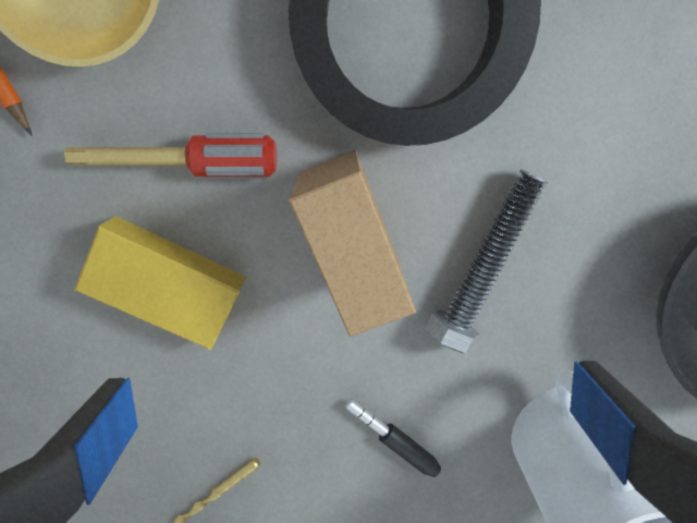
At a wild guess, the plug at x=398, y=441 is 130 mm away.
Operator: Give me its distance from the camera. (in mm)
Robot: 312
